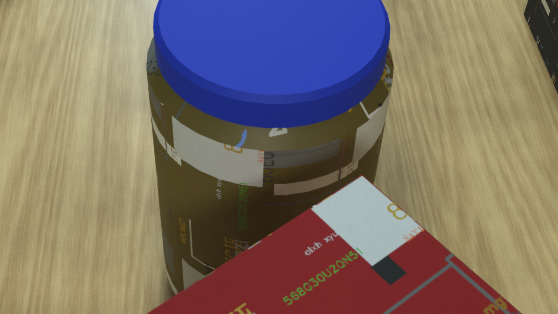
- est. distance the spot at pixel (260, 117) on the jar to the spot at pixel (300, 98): 1.4 centimetres
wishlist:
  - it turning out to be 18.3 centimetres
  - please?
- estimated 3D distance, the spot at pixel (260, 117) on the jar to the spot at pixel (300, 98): 1.4 centimetres
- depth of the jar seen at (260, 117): 28.6 centimetres
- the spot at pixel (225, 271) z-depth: 21 centimetres
